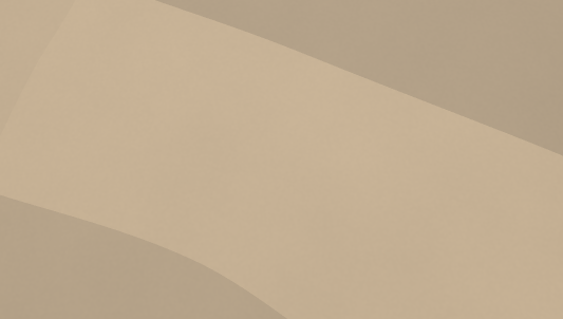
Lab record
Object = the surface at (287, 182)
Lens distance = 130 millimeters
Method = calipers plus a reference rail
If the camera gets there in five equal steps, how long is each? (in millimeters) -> 26
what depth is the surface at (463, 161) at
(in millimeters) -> 132
